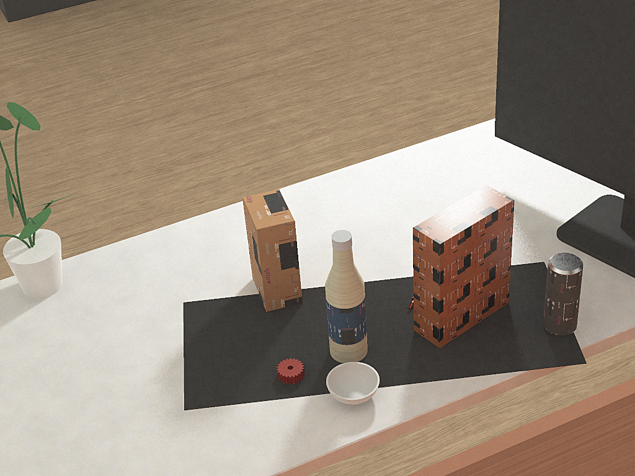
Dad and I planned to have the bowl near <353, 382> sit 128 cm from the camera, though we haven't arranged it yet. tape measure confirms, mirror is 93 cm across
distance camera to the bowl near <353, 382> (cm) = 174
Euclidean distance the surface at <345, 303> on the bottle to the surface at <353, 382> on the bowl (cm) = 13
